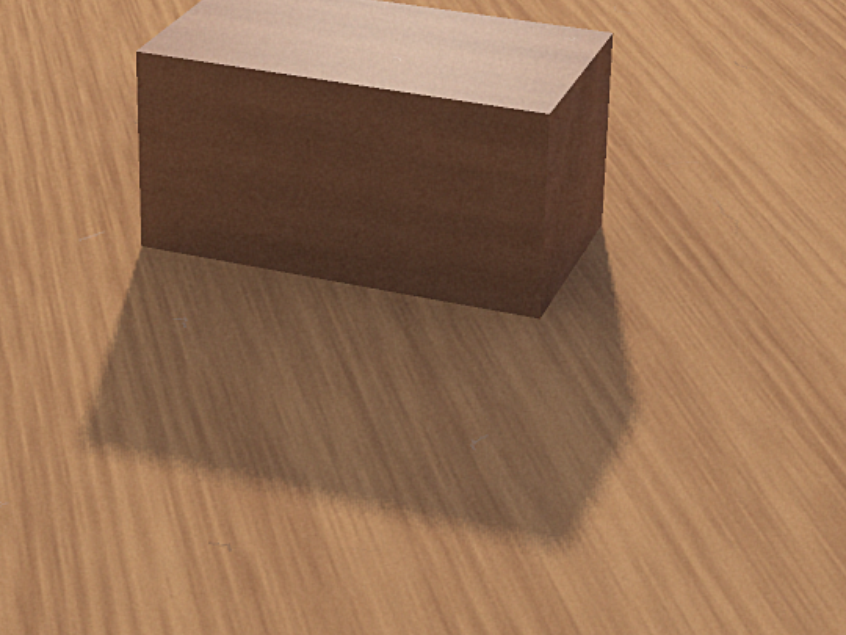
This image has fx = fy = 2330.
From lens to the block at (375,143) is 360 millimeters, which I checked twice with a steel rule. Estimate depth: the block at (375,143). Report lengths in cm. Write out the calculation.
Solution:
Depth ≈ 36.0 cm (as stated)
There's nothing to calculate: the depth is 36.0 cm.
